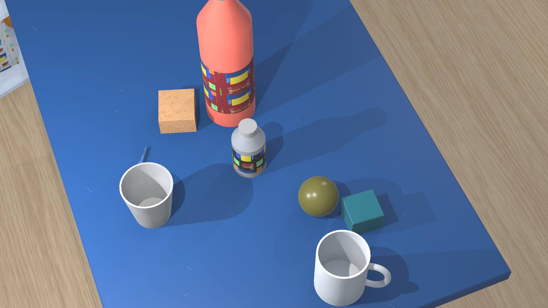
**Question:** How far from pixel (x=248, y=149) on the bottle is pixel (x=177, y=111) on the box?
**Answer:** I'd say 0.17 metres.

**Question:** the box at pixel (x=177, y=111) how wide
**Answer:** Roughly 0.07 metres.

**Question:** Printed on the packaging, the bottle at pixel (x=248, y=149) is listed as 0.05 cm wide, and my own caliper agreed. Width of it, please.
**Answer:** That 0.05 cm doesn't fit this picture. I'd estimate 0.05 metres.

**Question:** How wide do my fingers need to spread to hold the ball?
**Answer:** 0.06 metres

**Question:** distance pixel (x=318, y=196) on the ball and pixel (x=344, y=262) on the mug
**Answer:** 0.11 metres

